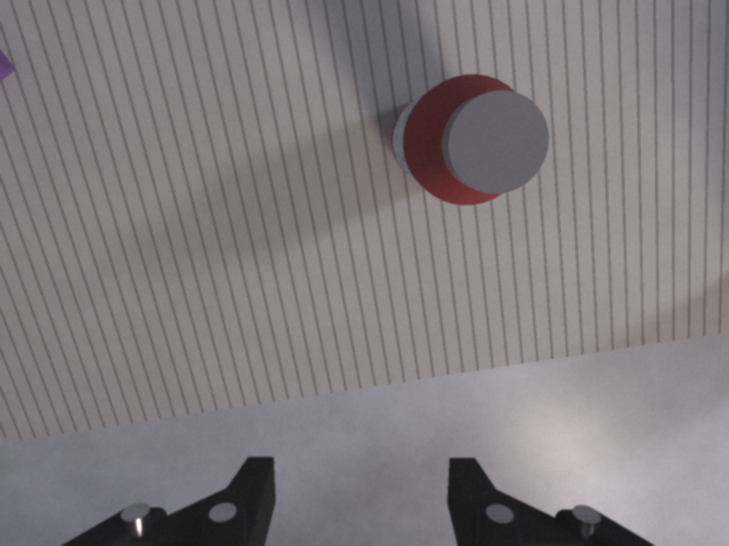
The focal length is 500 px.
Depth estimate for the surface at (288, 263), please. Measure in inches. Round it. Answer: 12 inches.
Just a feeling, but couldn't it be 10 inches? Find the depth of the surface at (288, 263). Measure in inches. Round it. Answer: 12 inches.
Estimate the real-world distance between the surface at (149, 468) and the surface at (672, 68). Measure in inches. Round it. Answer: 16 inches.
